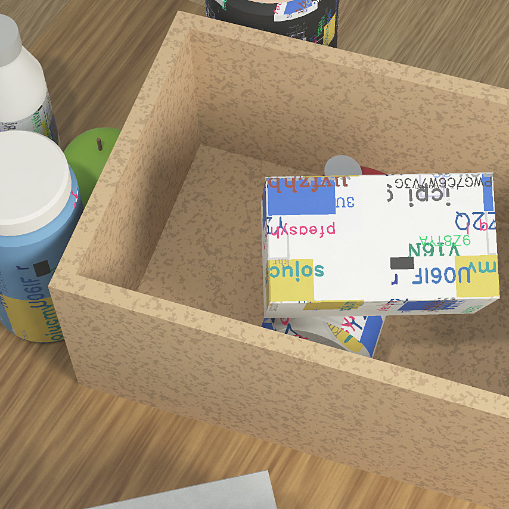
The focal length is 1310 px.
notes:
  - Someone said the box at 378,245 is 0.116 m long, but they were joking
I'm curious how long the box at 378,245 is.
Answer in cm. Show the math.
Distance from the camera ≈ 67.4 cm
Edge pixels: (262, 247), (496, 242)
Span in pixels = √((496 − 262)² + (247 − 242)²) = 234 px
Real span = distance from the camera × span in pixels ÷ focal length = 67.4 × 234 ÷ 1310 = 12.0 cm
